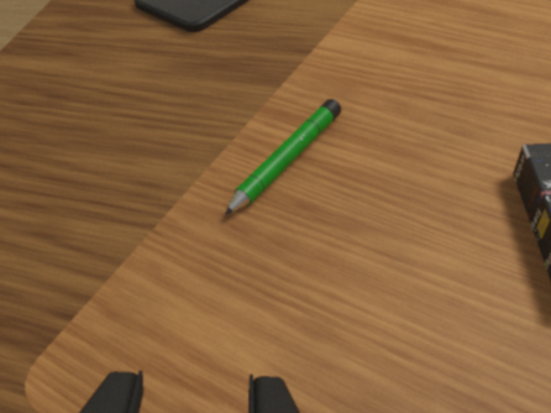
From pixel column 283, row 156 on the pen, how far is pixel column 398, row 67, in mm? 108
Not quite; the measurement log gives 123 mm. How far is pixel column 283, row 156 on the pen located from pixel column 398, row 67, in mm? 123
